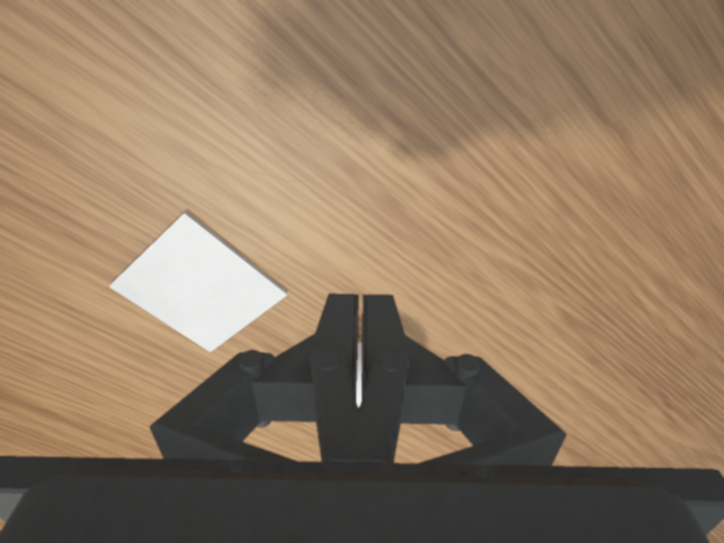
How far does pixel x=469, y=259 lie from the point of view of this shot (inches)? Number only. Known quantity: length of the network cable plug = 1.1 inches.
6.8
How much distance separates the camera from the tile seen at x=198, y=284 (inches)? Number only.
7
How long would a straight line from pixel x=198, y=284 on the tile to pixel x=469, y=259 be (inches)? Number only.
4.2
